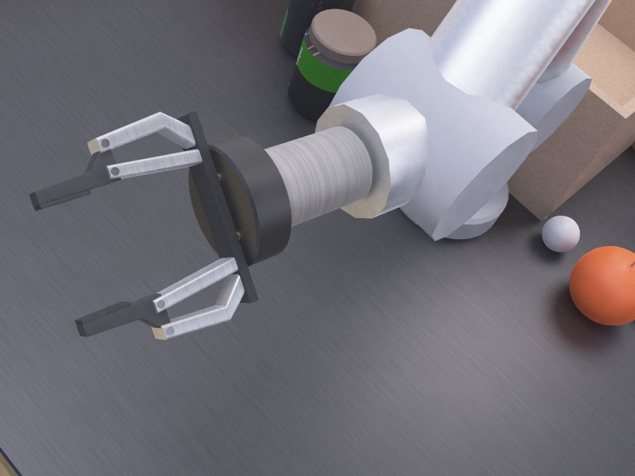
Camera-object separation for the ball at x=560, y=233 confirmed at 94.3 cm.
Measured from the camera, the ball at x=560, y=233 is 94.3 cm away.
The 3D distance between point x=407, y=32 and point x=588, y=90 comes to 36.9 cm.
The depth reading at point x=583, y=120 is 88.9 cm.
